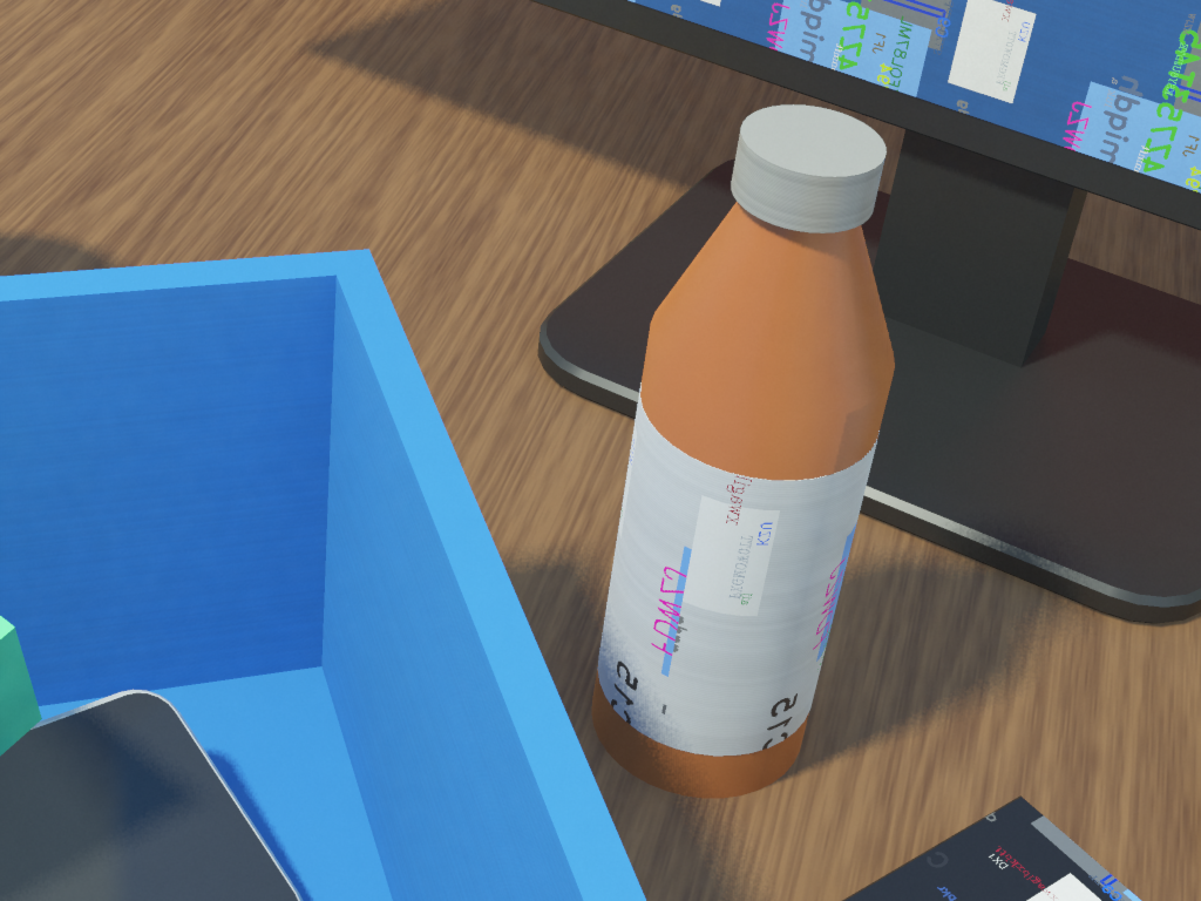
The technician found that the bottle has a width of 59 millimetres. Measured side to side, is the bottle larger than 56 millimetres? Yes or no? yes
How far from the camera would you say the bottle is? 465 millimetres
